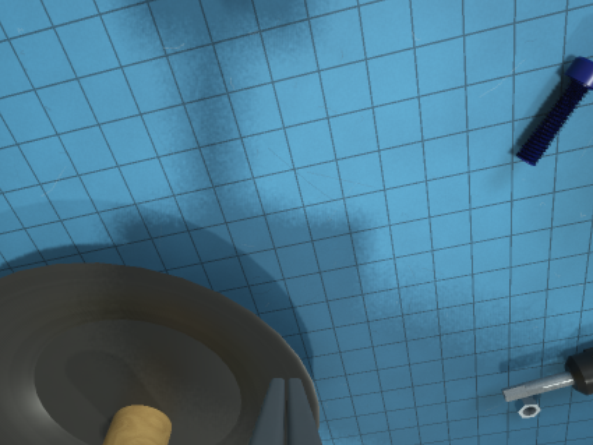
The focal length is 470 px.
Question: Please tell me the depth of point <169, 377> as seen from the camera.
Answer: 8.5 inches.

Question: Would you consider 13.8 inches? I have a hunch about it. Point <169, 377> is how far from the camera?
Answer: Around 8.5 inches.

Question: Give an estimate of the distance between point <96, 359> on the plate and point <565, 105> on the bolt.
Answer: About 8.3 inches.

